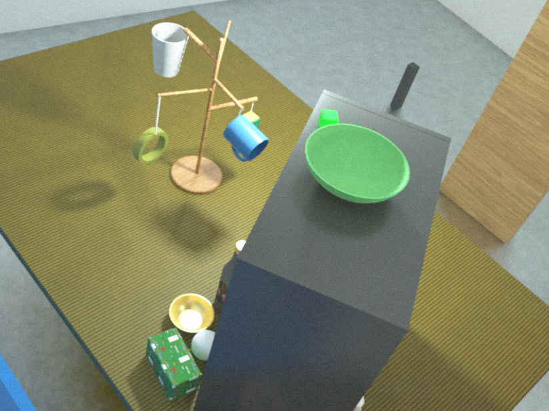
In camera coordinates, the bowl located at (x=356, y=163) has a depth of 117 cm.
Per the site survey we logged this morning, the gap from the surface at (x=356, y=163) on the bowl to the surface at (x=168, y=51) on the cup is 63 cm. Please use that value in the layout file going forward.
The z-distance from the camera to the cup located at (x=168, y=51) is 155 cm.
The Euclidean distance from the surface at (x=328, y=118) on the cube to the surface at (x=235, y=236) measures 60 cm.
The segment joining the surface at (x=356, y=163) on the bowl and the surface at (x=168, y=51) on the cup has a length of 63 cm.
